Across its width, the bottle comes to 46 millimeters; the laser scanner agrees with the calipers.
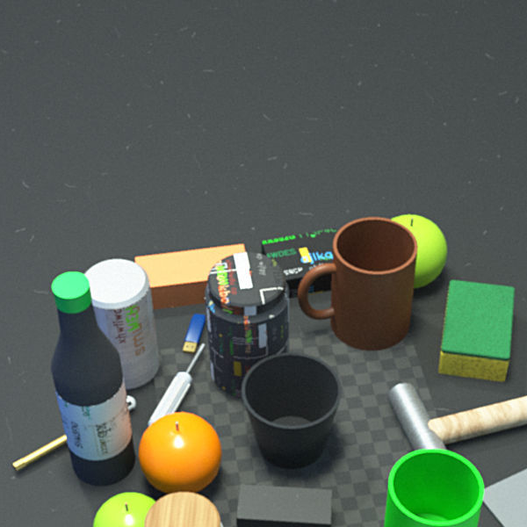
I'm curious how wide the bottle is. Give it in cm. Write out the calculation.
Actual size ≈ 4.6 cm (from the question)
There's nothing to calculate: the width is 4.6 cm.
